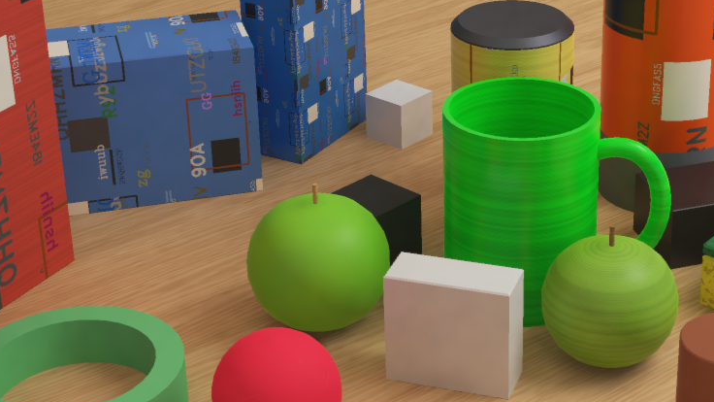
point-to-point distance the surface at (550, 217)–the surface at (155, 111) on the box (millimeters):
254
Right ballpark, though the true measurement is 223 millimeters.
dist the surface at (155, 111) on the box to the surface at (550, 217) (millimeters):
223
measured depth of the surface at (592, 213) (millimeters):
694
